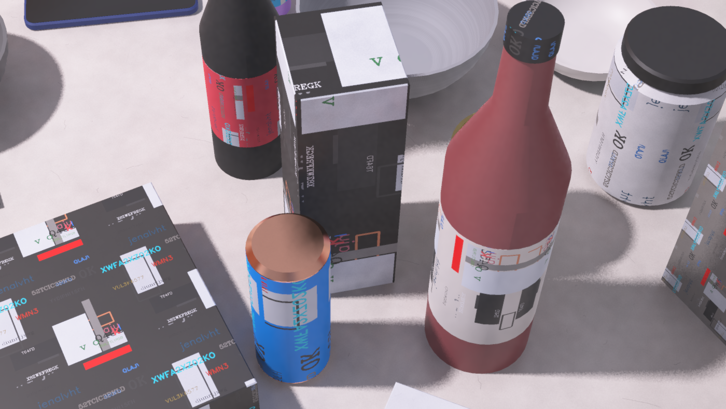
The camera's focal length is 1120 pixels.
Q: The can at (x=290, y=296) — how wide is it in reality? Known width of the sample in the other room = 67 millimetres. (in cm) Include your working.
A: Depth ≈ 72.1 cm
Opposite edges: (250, 298), (330, 298)
Size in the image = 330 − 250 = 80 px
Actual size = depth × size in the image ÷ focal length = 72.1 × 80 ÷ 1120 = 5.2 cm
